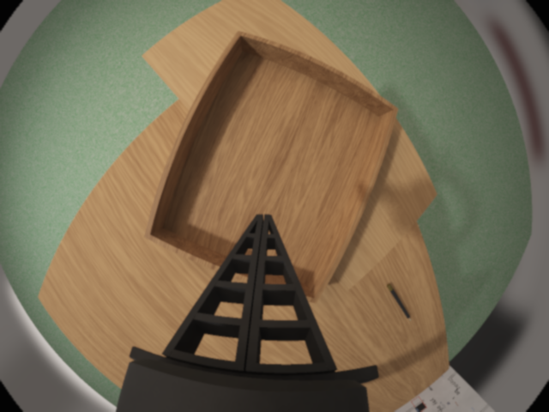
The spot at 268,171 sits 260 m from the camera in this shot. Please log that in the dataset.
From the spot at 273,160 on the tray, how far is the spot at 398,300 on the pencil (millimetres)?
About 341 millimeters
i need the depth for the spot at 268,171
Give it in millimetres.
That 260 m doesn't fit this picture. I'd estimate 258 millimeters.
